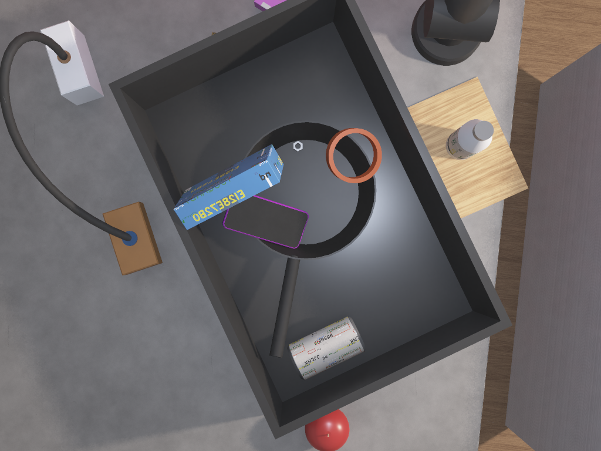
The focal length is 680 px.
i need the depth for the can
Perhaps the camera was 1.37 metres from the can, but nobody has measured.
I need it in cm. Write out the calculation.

Real size ≈ 12.0 cm
Edges: (293, 363), (358, 332)
Size in pixels = √((358 - 293)² + (363 - 332)²) = 72 px
Distance = focal length · real size / size in pixels = 680 · 12.0 / 72 = 113.3 cm
